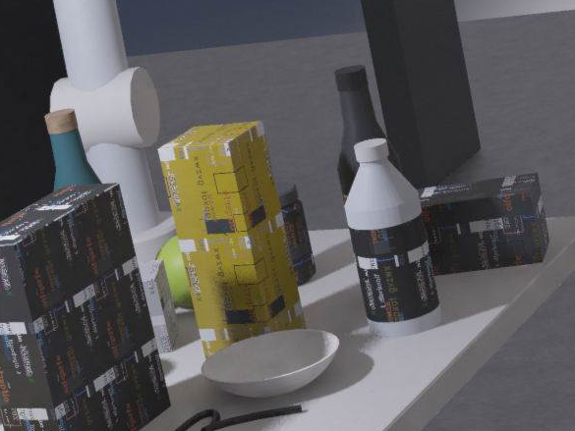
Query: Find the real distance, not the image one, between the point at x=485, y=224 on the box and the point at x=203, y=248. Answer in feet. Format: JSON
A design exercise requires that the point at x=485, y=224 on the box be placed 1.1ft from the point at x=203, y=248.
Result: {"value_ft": 1}
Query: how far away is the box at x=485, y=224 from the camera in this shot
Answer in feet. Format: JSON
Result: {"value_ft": 6.8}
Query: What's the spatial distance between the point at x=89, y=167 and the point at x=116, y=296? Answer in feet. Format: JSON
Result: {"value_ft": 1}
